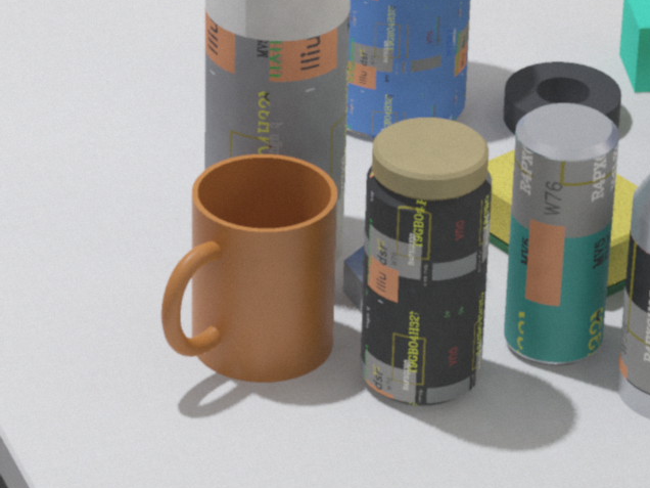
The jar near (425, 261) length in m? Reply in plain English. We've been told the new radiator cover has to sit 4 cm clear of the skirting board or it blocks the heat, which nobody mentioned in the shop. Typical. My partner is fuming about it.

My estimate is 0.15 m.

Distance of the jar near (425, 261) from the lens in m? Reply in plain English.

Around 1.7 m.

